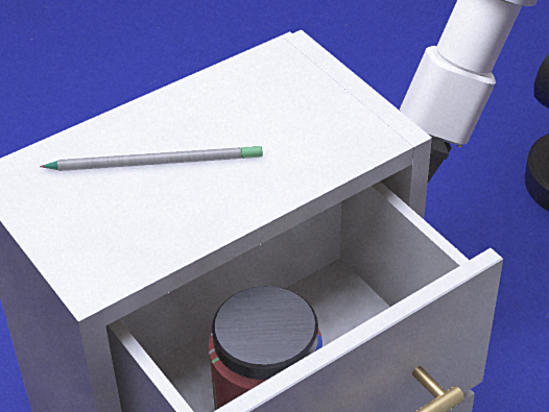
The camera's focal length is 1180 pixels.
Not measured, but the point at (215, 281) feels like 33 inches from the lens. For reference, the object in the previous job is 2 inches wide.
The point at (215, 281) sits 34 inches from the camera.
